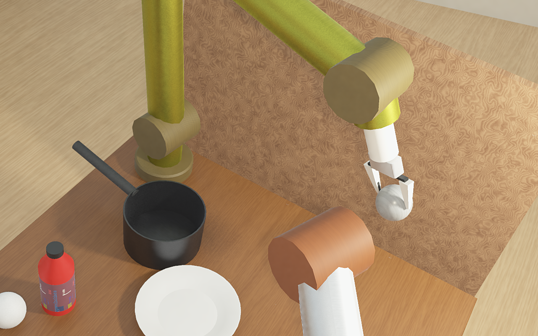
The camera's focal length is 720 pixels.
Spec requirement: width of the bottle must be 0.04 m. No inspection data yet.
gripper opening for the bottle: 0.06 m
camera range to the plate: 1.43 m
